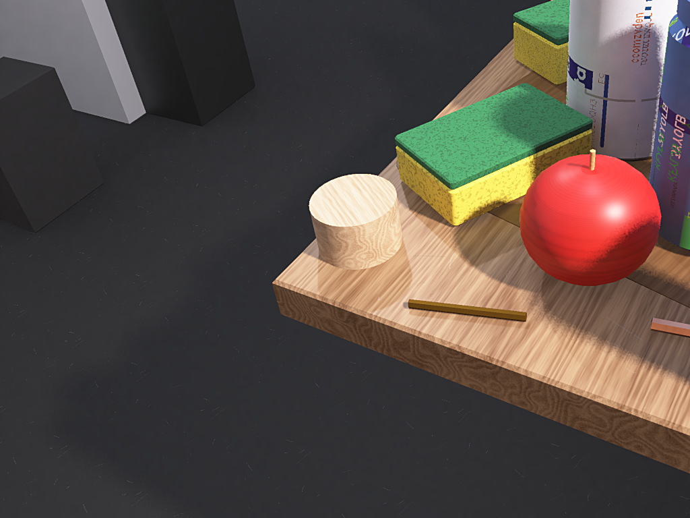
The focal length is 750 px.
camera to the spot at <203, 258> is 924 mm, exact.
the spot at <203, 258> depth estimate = 924 mm
